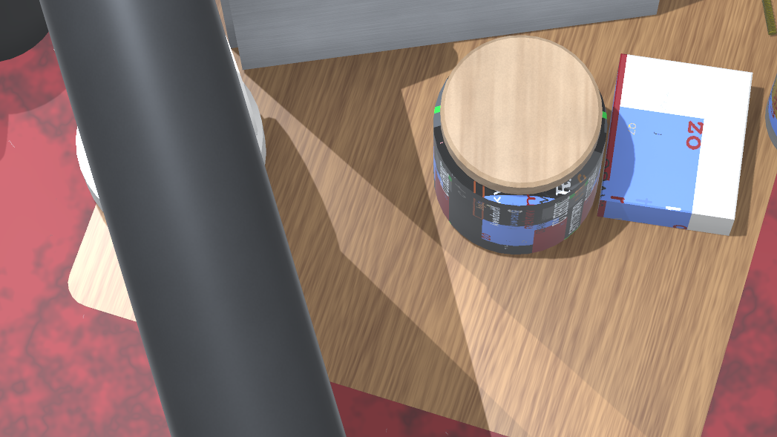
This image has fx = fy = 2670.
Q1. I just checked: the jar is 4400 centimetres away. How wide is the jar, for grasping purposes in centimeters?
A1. About 9 centimetres.

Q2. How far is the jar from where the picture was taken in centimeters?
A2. Roughly 131 centimetres. The 4400 centimetres figure must have the wrong number or unit.

